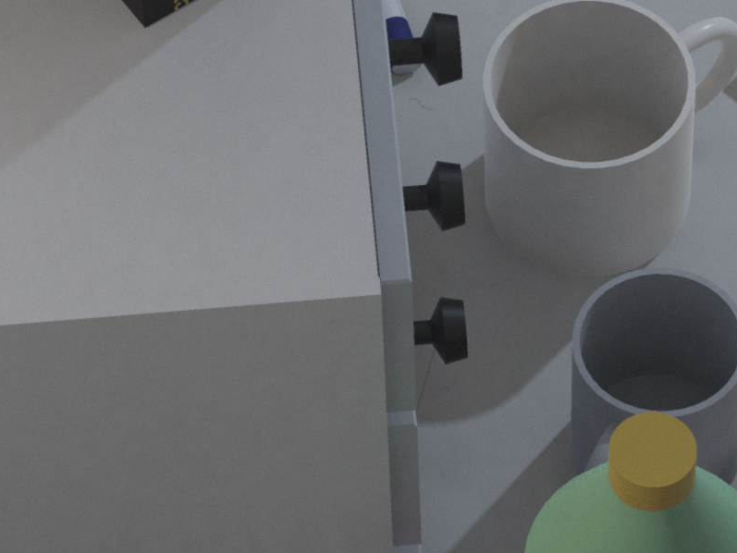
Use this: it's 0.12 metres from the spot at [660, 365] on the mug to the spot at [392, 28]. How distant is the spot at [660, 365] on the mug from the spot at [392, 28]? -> 0.12 metres
